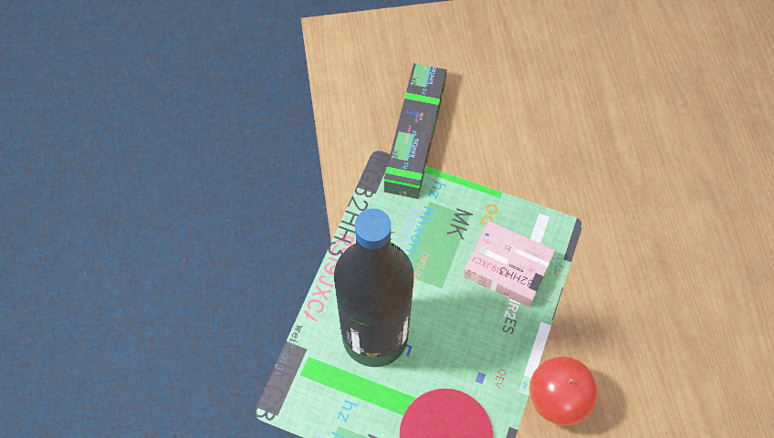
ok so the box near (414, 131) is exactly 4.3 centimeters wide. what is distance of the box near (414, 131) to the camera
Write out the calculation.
True size: about 4.3 cm (given)
Edges: (397, 126), (432, 134)
Size in the image = sqrt((432 - 397)^2 + (134 - 126)^2) = 36 px
Focal length: about 850 px
Distance = focal length * true size / size in the image = 850 * 4.3 / 36 = 101.5 cm
